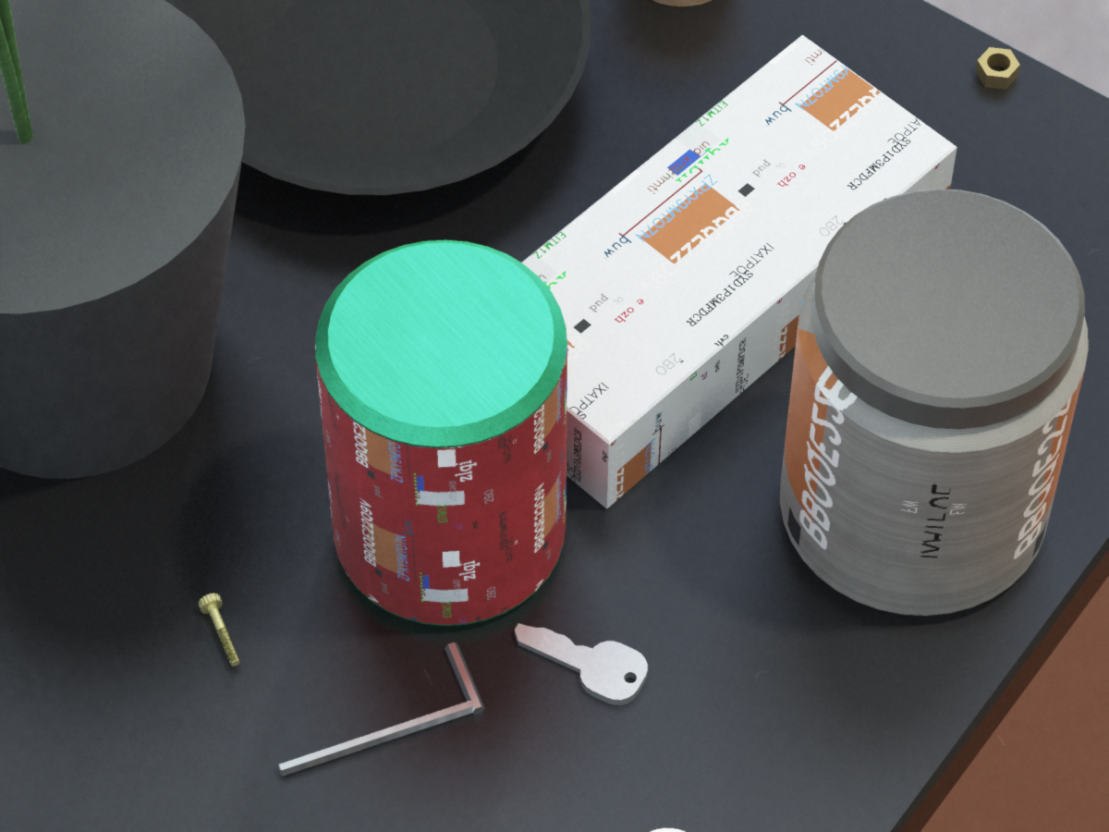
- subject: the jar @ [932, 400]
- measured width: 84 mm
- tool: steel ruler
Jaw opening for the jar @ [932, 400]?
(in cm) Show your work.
Actual size ~ 8.4 cm (given)
No estimate is needed, so the answer is 8.4 cm.
